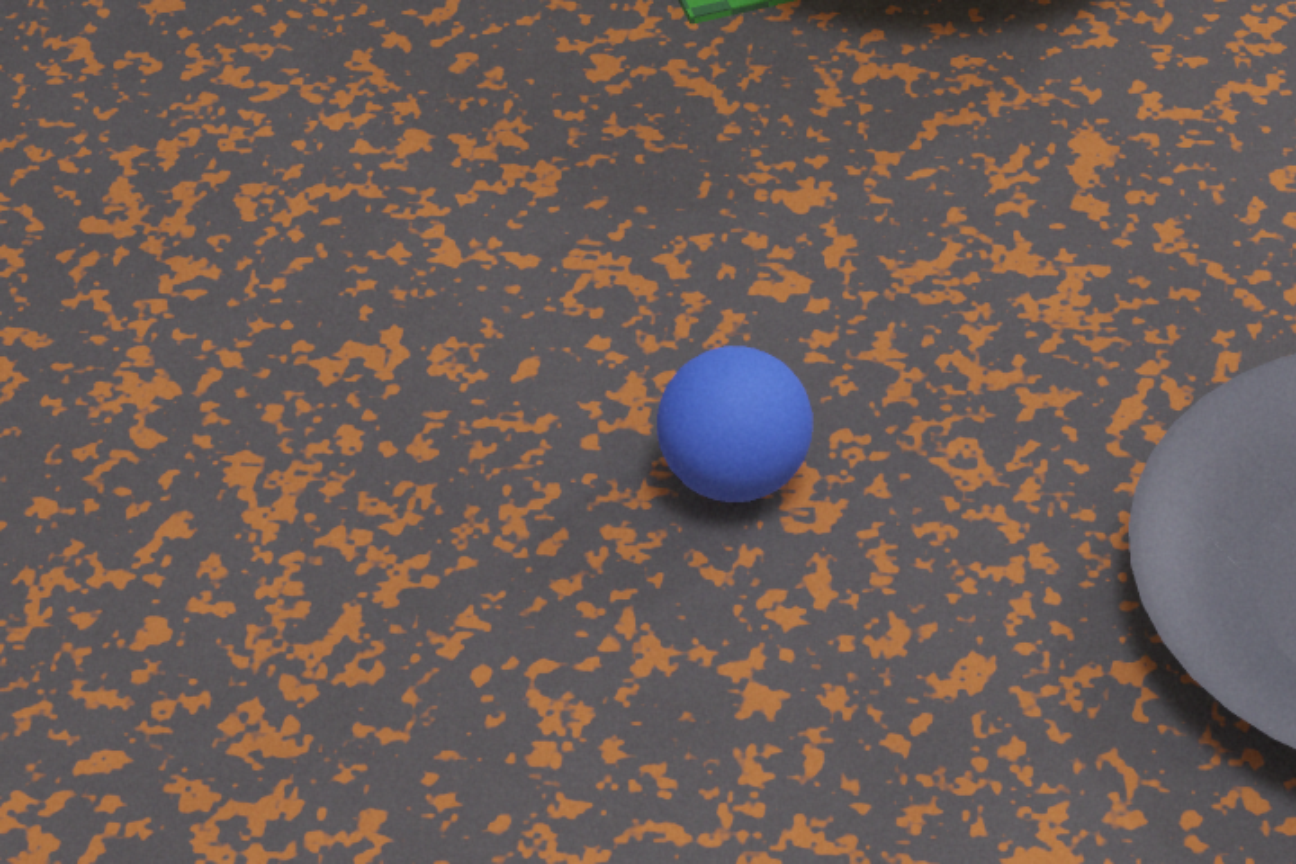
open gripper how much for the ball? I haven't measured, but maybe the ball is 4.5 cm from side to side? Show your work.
Distance from the camera ≈ 80.1 cm
Endpoints: (657, 423), (810, 423)
Size in the image = 810 − 657 = 153 px
Focal length ≈ 3180 px
Real size = distance from the camera × size in the image / focal length = 80.1 × 153 / 3180 = 3.9 cm
